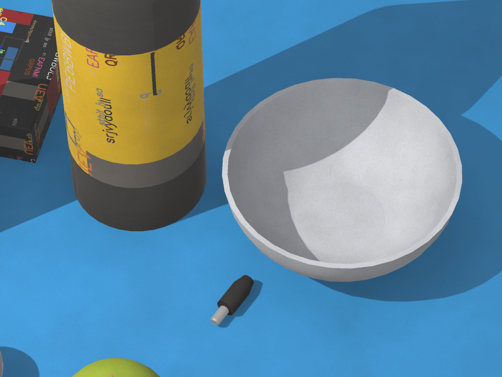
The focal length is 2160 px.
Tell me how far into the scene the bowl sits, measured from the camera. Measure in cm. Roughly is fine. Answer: About 123 centimetres.
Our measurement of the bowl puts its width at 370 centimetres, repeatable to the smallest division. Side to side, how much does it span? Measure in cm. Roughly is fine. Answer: It looks closer to 13 centimetres, so I'd double-check that 370 centimetres.
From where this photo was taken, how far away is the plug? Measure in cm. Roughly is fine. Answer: About 117 centimetres.
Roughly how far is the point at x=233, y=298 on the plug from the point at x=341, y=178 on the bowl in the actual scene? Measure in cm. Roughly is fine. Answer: About 11 centimetres.
